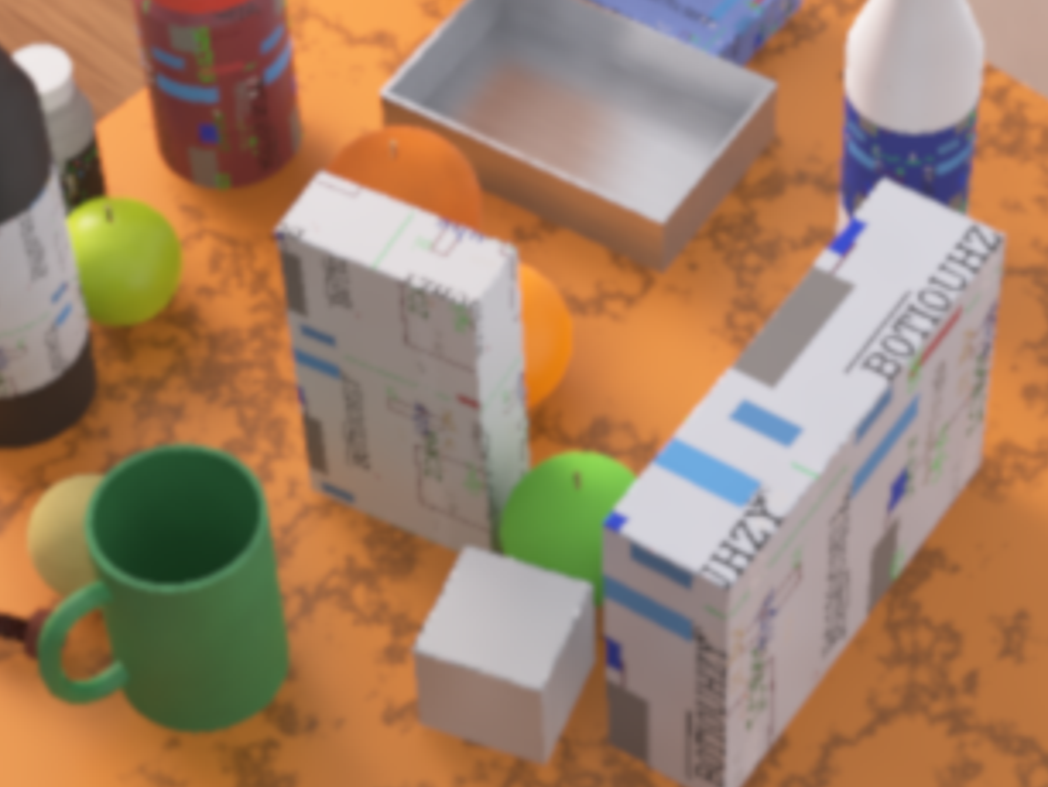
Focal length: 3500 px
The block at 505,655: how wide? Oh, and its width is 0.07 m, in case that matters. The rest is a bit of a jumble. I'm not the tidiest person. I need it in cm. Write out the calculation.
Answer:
Actual span ~ 7.0 cm (your figure)
No estimate is needed, so the answer is 7.0 cm.
